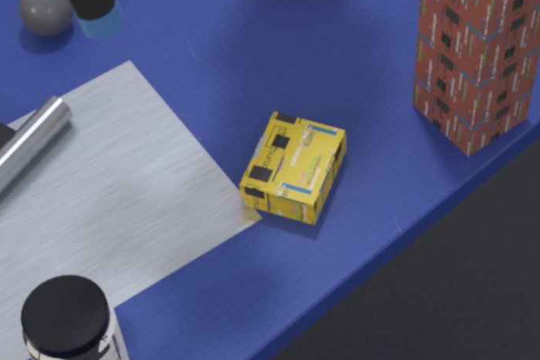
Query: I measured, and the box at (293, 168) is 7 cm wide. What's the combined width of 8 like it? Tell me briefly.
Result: It works out to 56 cm.
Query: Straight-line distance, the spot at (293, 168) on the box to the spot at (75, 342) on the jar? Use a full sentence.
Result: The spot at (293, 168) on the box and the spot at (75, 342) on the jar are 26 cm apart.
